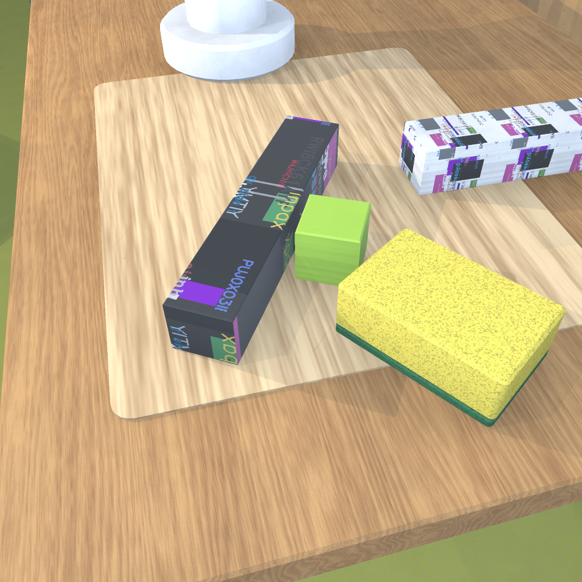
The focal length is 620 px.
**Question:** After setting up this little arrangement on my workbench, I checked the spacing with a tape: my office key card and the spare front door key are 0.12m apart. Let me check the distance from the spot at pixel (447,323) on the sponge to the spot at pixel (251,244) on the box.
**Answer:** roughly 0.122m

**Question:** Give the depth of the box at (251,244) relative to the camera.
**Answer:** roughly 0.364m

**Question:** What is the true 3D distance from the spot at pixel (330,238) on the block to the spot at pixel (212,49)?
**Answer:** roughly 0.288m

